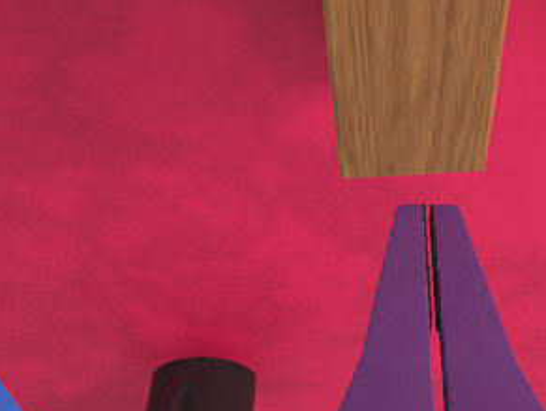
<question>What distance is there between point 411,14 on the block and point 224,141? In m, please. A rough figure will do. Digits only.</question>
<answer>0.15</answer>
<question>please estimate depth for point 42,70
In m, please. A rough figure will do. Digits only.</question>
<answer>0.26</answer>
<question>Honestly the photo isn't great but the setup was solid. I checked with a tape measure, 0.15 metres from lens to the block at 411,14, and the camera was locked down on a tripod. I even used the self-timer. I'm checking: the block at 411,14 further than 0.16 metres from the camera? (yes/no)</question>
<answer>no</answer>
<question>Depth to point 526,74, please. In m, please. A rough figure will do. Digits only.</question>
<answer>0.24</answer>
